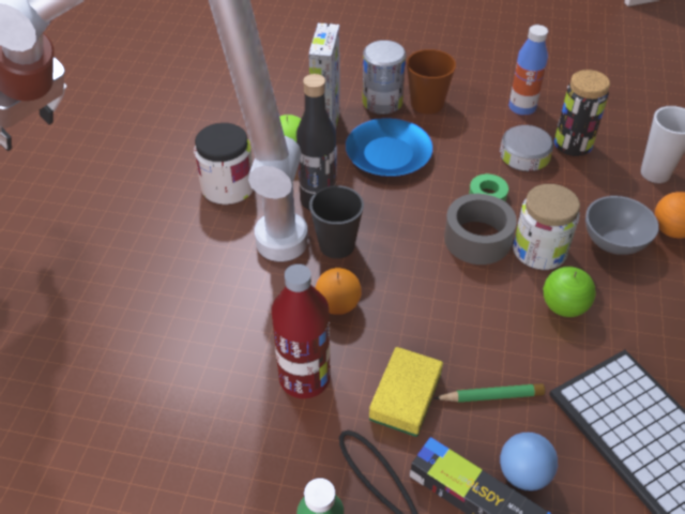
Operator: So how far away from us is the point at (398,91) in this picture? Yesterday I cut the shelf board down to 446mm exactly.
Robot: approximately 1397mm
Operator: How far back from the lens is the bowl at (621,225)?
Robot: approximately 1234mm
